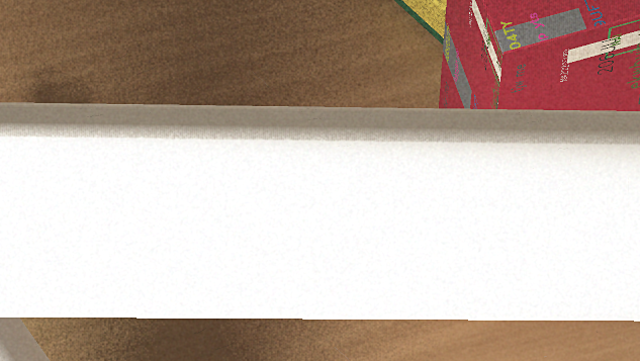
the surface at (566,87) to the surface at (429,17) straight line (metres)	0.17
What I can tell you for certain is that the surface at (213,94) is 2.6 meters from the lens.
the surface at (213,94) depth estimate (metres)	2.6
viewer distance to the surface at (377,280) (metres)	2.01
